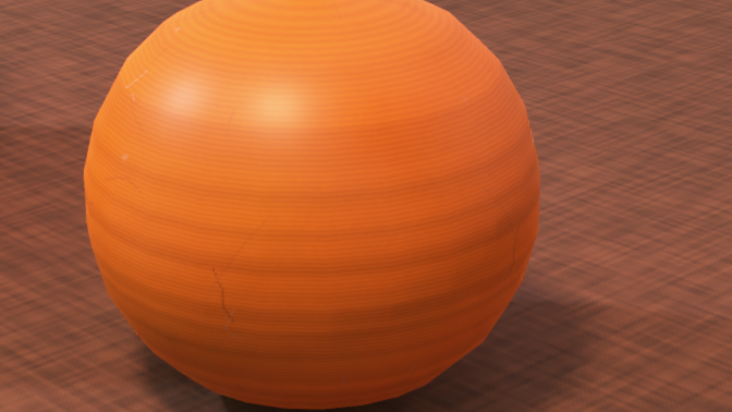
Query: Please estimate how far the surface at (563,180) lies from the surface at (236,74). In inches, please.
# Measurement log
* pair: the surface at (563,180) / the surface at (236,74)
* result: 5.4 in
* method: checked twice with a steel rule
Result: 5.4 in
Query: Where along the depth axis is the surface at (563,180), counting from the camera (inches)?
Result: 15.1 in
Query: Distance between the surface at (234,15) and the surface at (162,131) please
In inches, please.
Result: 0.8 in
